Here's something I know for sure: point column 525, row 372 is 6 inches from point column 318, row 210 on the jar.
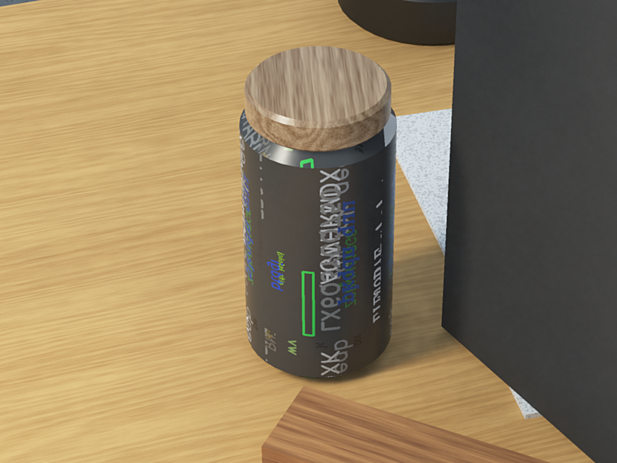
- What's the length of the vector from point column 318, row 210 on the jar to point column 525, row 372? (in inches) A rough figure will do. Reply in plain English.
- 6 inches
